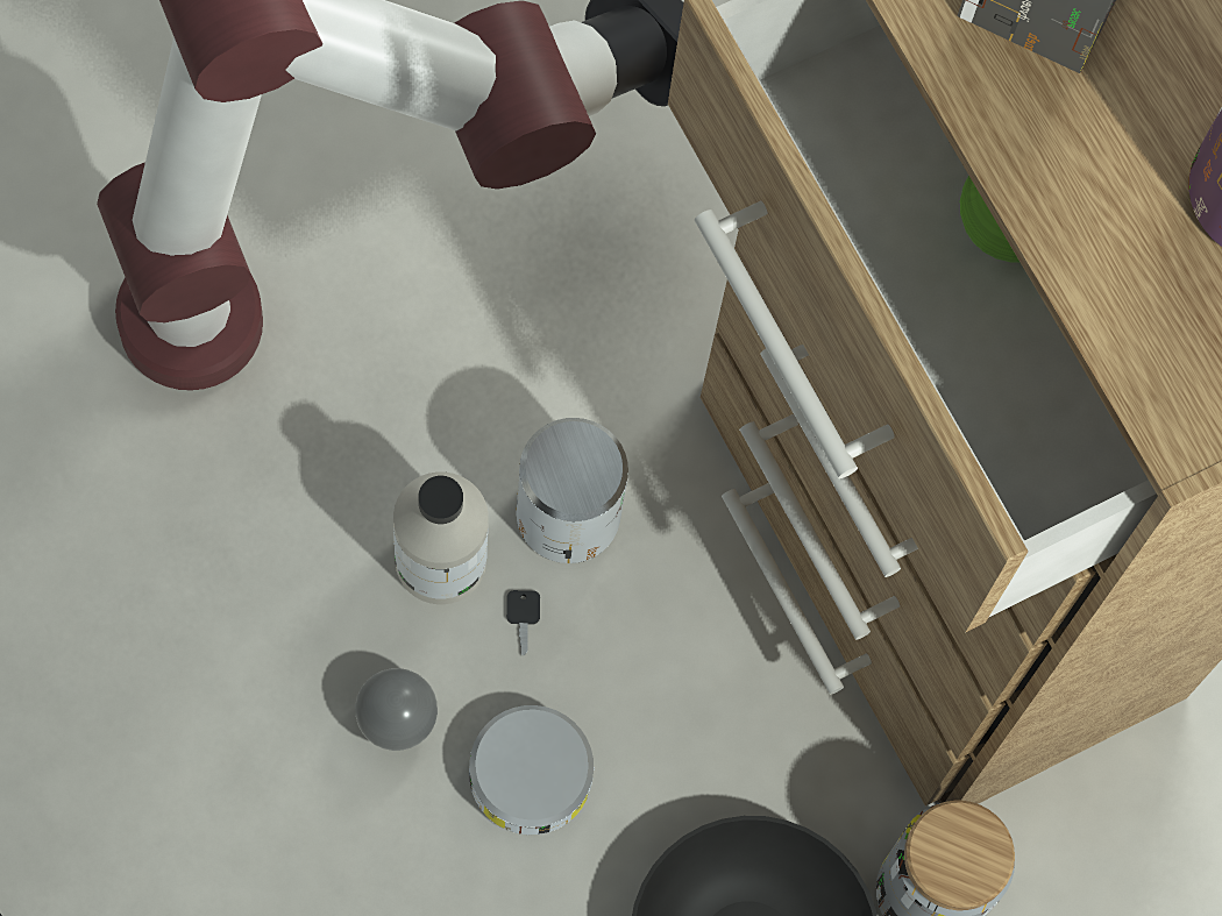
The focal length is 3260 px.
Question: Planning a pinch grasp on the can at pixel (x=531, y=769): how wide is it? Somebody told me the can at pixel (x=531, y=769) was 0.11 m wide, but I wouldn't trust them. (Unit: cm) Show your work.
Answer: Distance from the camera ≈ 222.3 cm
Edge pixels: (469, 769), (592, 769)
Apparent size = 592 - 469 = 123 px
Real size = distance from the camera × apparent size / focal length = 222.3 × 123 / 3260 = 8.4 cm
